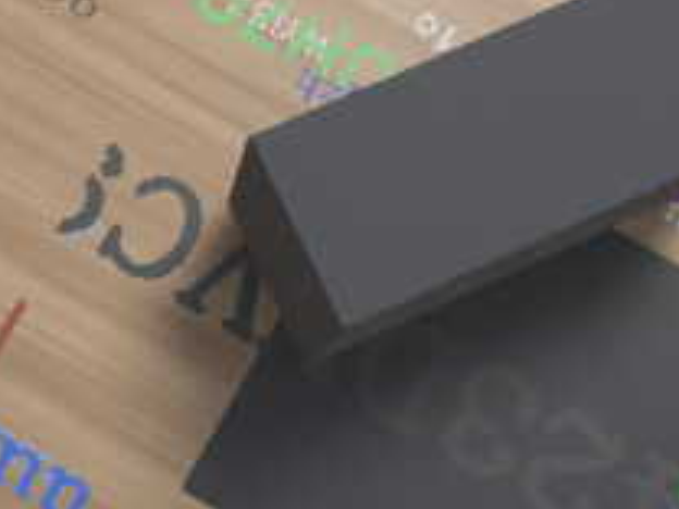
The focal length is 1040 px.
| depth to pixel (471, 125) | 17 cm |
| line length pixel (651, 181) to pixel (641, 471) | 5.5 cm |
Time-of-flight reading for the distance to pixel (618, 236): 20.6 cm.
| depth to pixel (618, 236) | 20.6 cm |
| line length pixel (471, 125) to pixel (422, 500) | 6.5 cm |
